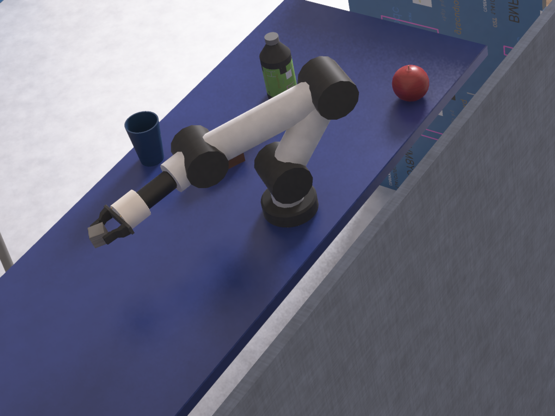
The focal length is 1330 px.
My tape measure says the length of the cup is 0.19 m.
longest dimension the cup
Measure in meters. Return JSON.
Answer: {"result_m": 0.19}
